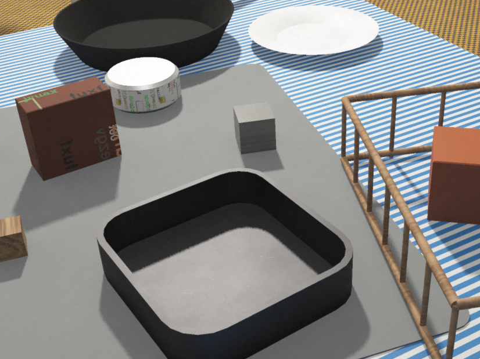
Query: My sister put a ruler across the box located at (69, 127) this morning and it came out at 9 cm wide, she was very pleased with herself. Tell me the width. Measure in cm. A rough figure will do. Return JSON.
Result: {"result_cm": 9}
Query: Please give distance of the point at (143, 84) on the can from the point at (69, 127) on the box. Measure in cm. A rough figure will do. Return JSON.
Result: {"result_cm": 13}
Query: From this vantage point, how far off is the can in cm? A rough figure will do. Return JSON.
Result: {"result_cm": 83}
